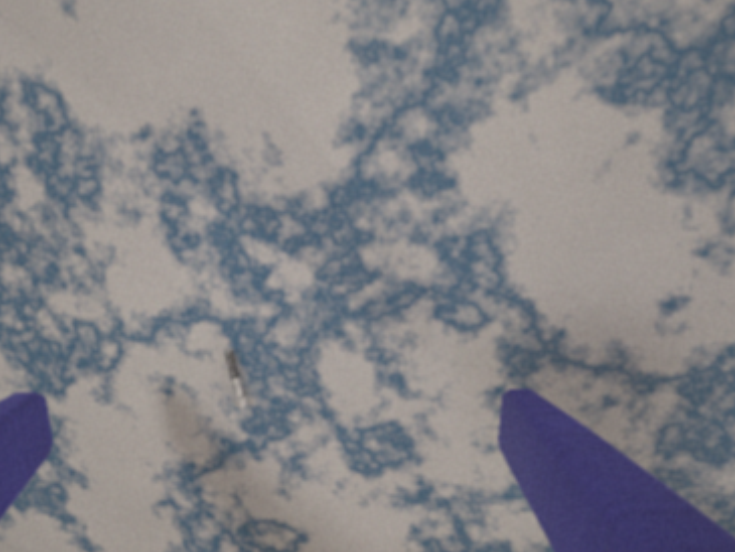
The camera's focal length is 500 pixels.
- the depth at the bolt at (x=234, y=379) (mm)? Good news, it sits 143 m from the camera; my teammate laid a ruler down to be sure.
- 143 m can't be right. It looks like about 143 millimetres.
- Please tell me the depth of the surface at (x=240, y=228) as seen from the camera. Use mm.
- 128 millimetres
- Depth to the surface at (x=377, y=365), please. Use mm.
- 140 millimetres
